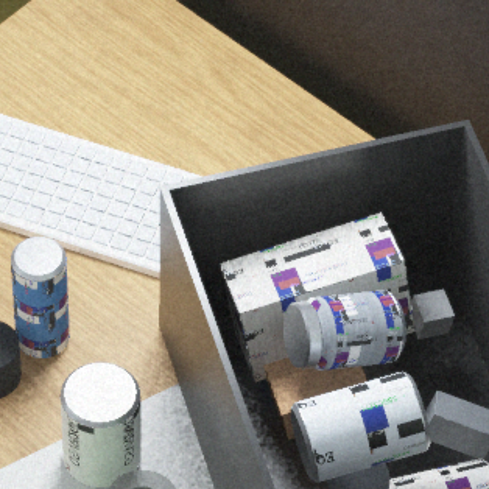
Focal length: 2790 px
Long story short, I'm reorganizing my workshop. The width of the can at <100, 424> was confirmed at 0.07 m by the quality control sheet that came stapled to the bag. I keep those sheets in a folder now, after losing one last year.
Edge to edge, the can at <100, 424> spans 0.07 m.
